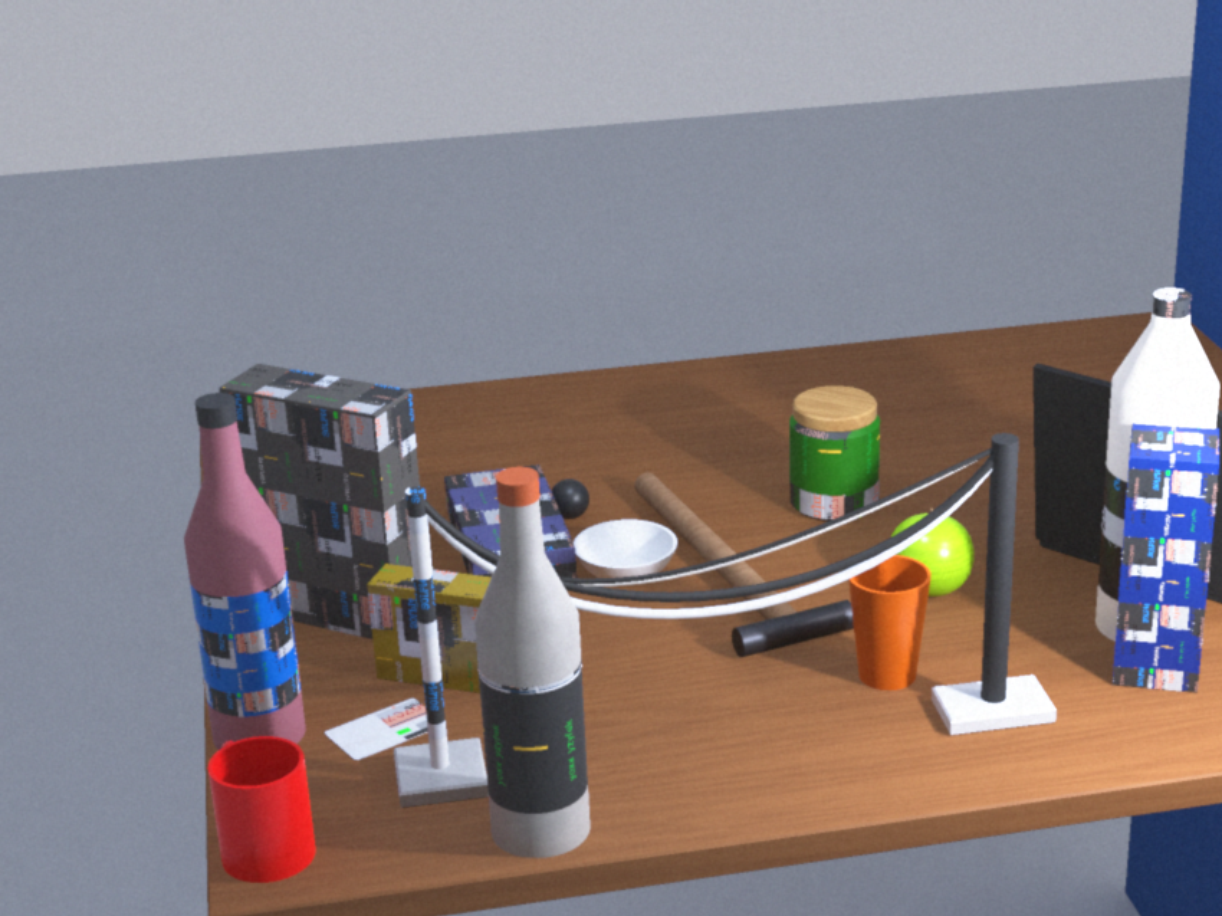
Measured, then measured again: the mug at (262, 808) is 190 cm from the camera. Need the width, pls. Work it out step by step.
Distance from the camera = 190.0 cm (as stated)
Opposite edges: (217, 815), (309, 803)
Apparent size = √((309 − 217)² + (815 − 803)²) = 93 px
Focal length ≈ 2170 px
True size = distance from the camera × apparent size / focal length = 190.0 × 93 / 2170 = 8.1 cm
